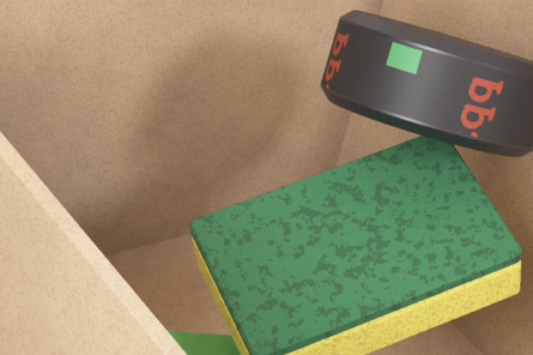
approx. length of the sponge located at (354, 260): 106 mm
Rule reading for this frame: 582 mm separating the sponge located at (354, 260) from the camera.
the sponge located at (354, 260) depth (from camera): 582 mm
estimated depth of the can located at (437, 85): 573 mm
